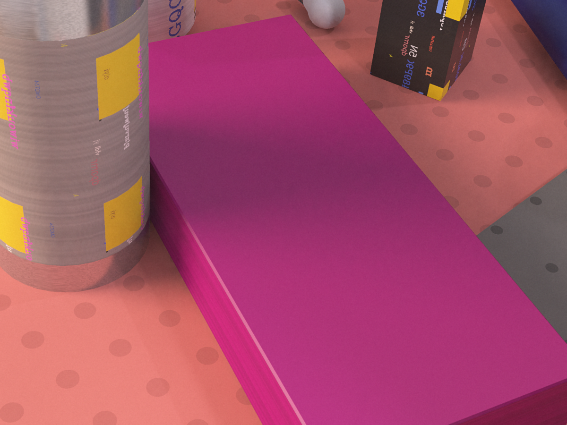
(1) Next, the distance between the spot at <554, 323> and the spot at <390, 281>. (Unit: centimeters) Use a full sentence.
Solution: The segment joining the spot at <554, 323> and the spot at <390, 281> has a length of 7.8cm.
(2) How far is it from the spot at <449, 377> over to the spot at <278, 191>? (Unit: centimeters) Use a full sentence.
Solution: A string stretched from the spot at <449, 377> to the spot at <278, 191> would measure 10.2cm.
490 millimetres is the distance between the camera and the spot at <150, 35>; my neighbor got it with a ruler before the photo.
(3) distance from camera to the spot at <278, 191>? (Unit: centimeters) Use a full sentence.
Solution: In camera coordinates, the spot at <278, 191> has a depth of 39cm.
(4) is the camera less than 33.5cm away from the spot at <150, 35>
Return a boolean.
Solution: false
